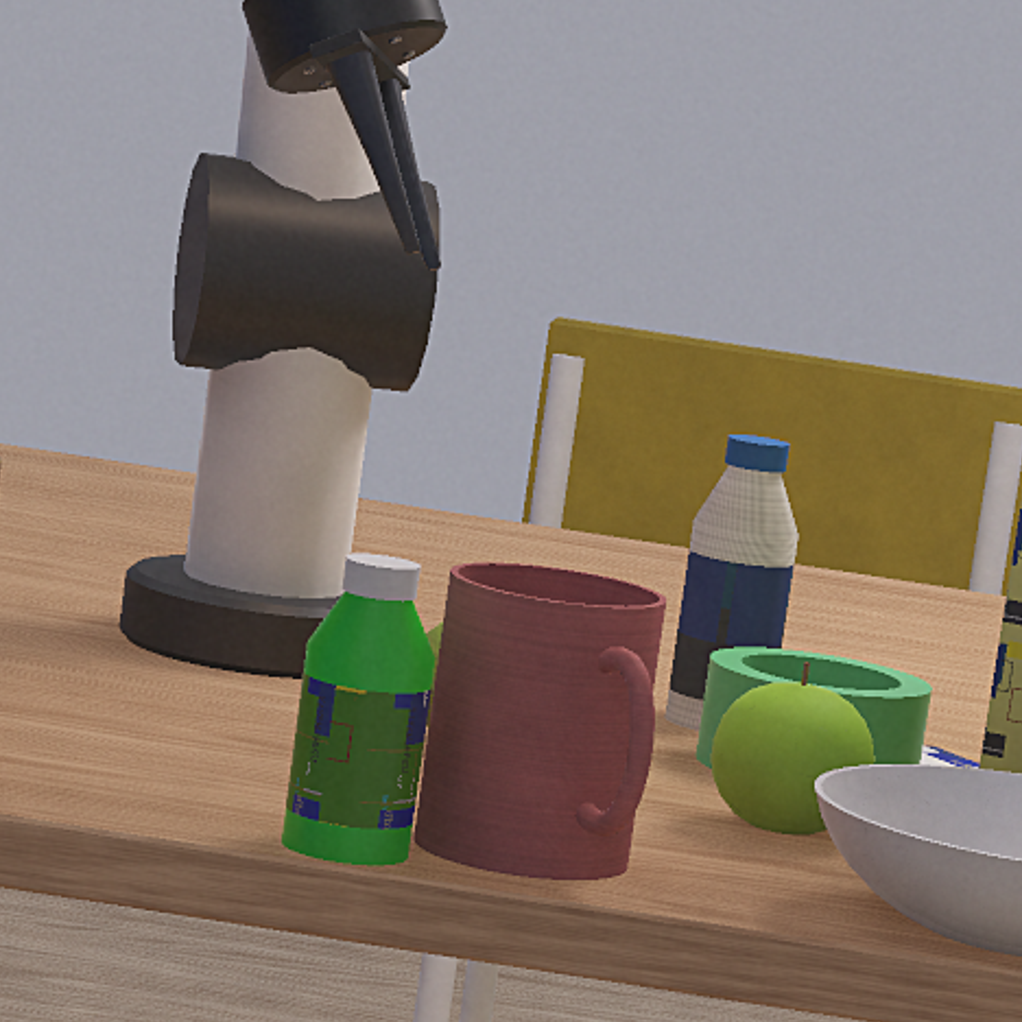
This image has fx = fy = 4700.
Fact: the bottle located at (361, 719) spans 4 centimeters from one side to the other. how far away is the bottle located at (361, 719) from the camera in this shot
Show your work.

Real span = 4.0 cm (your figure)
Endpoints: (299, 700), (427, 717)
Span in the image = √((427 − 299)² + (717 − 700)²) = 129 px
Depth = focal length × real span / span in the image = 4700 × 4.0 / 129 = 145.7 cm
